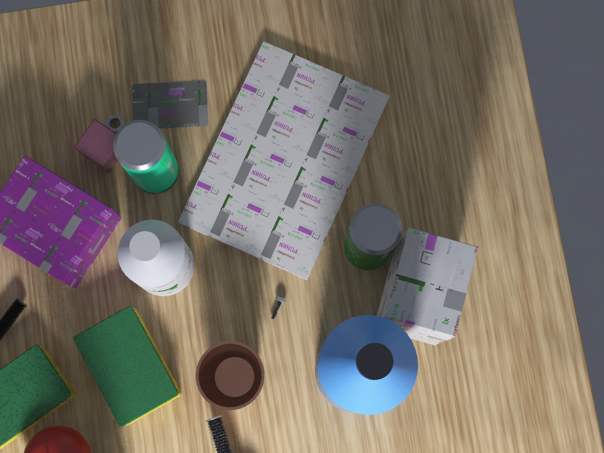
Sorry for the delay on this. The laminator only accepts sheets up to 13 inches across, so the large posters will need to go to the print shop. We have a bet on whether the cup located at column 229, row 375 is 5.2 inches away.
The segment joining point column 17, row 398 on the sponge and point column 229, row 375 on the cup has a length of 9 inches.
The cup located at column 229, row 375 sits 45.6 inches from the camera.
